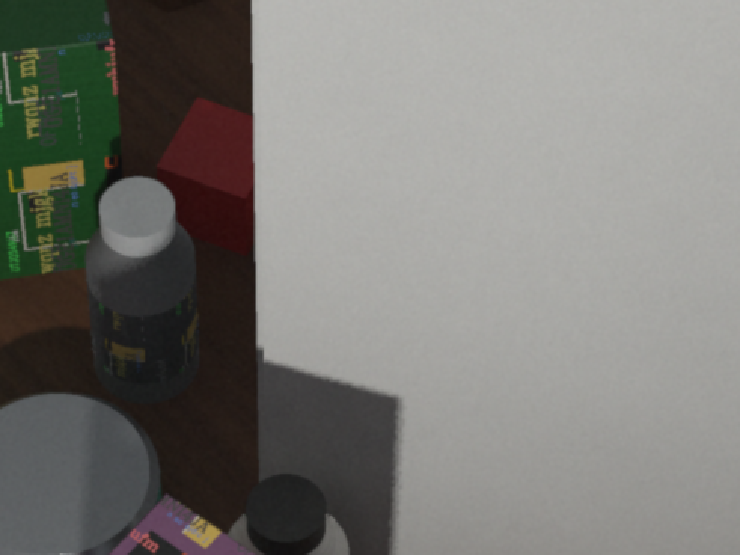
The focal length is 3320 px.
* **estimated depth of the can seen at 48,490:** 1.325 metres.
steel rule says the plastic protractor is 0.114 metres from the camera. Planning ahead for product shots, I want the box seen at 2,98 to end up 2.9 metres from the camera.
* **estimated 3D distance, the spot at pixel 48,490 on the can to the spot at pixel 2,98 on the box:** 0.158 metres.
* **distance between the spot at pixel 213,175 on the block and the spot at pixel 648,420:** 0.271 metres.
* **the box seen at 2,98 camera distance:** 1.328 metres.
